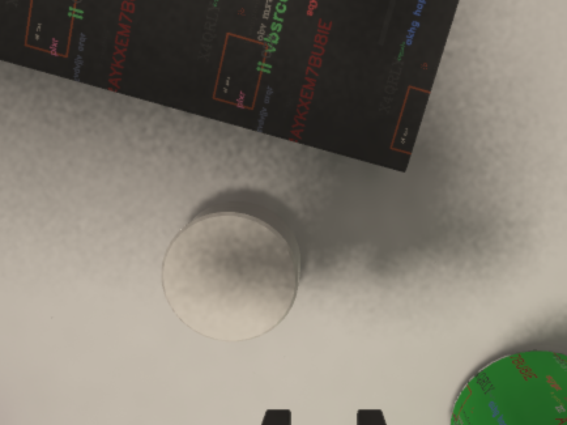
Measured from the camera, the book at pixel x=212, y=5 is 0.169 m away.
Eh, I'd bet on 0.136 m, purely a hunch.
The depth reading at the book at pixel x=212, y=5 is 0.169 m.
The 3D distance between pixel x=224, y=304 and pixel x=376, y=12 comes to 0.12 m.
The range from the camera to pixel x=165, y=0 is 0.169 m.
